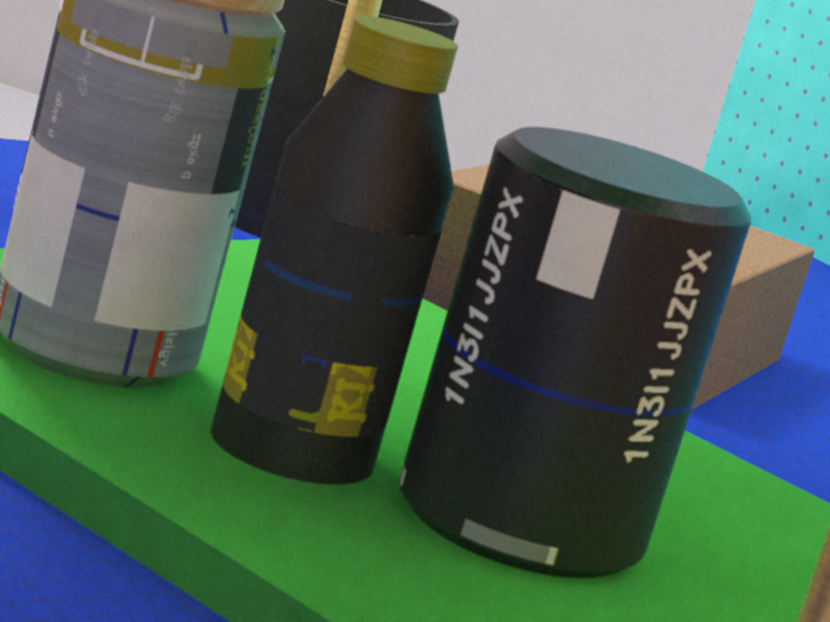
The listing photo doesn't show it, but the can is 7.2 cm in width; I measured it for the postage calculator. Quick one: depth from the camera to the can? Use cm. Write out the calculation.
Physical size ≈ 7.2 cm, as given
Edges: (445, 319), (697, 392)
Size in pixels = √((697 - 445)² + (392 - 319)²) = 262 px
Focal length ≈ 2140 px
Distance from the camera = focal length · physical size / size in pixels = 2140 · 7.2 / 262 = 58.8 cm
